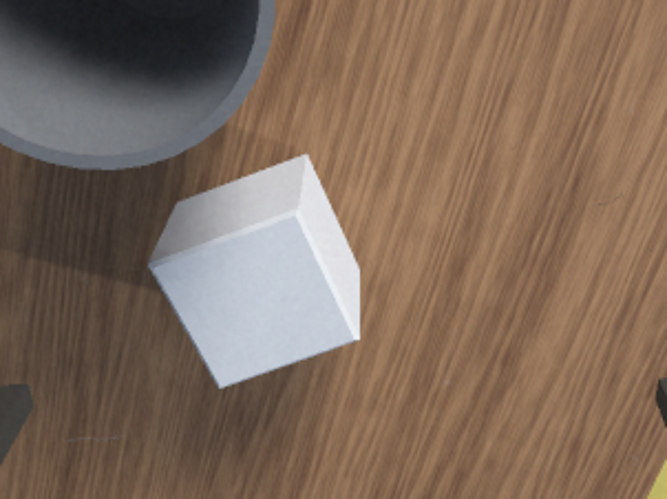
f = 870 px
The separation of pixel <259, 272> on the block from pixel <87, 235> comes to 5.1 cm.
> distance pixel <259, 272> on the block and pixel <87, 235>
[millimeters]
51 millimetres
